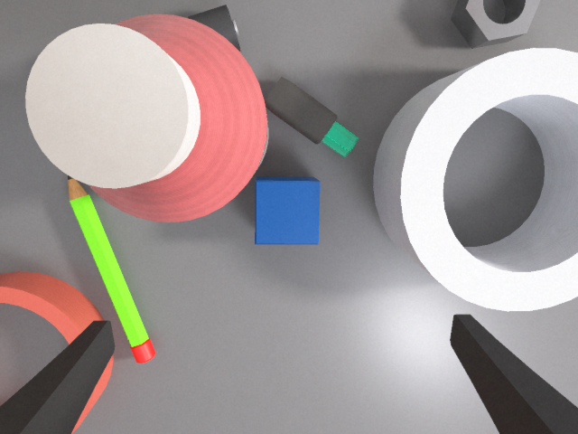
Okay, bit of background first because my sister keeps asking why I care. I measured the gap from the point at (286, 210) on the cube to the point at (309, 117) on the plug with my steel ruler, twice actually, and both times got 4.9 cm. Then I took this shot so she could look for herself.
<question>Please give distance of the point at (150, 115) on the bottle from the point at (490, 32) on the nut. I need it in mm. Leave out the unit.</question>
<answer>189</answer>
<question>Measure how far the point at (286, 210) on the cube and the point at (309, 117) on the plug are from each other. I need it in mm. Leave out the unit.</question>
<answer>49</answer>
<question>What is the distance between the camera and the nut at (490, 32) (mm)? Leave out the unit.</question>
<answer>203</answer>
